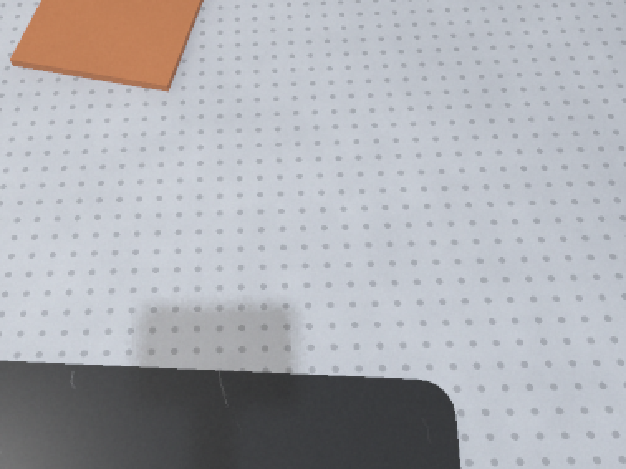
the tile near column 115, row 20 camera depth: 34.7 cm
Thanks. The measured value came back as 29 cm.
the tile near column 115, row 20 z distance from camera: 29 cm
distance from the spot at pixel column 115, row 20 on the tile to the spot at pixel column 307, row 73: 9.2 cm
